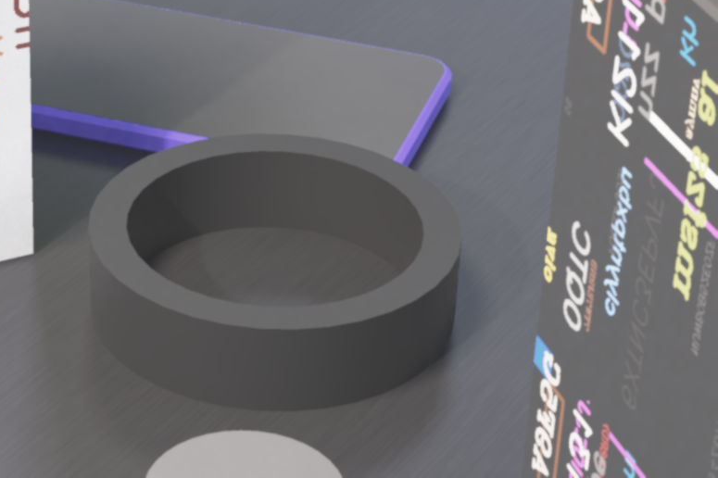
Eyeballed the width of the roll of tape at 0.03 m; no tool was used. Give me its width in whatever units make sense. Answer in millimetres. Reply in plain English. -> Measured across, the roll of tape comes to 92 mm.
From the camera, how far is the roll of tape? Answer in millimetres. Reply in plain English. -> The roll of tape has a depth from the camera of 559 mm.
